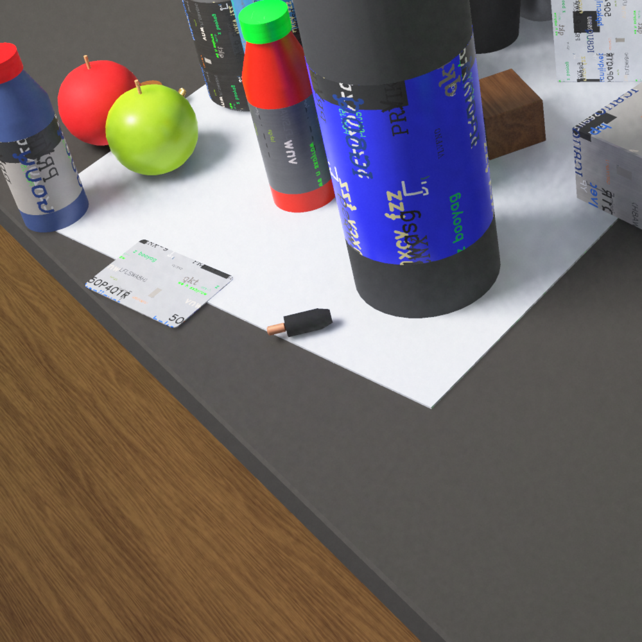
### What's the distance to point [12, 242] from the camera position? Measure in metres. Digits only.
2.029

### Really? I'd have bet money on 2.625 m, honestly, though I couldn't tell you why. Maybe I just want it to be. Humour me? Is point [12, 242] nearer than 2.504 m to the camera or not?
yep

